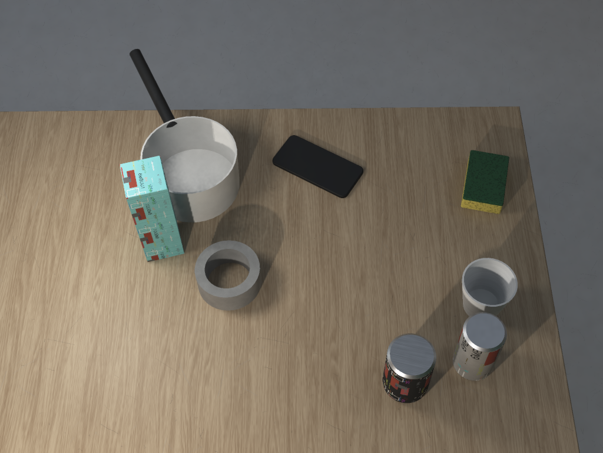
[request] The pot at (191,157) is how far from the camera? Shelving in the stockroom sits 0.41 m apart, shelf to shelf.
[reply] roughly 1.62 m
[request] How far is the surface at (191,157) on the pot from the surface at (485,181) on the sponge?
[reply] roughly 0.55 m
